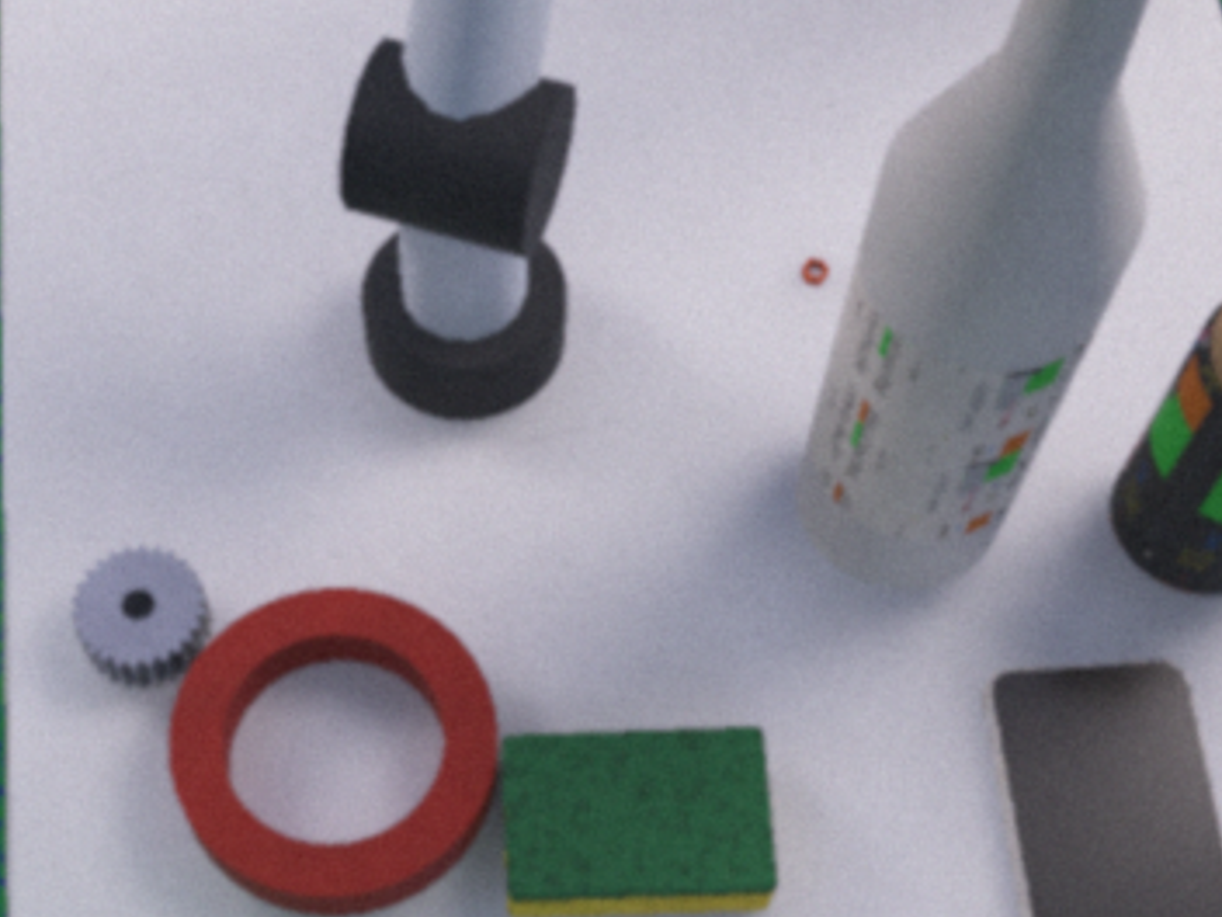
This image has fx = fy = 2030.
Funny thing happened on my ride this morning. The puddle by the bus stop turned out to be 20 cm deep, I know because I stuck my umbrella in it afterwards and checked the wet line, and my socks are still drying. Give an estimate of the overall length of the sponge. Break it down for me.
Depth ≈ 67.1 cm
Endpoints: (504, 826), (771, 817)
Span in the image = √((771 - 504)² + (826 - 817)²) = 267 px
Actual span = depth × span in the image / focal length = 67.1 × 267 / 2030 = 8.8 cm
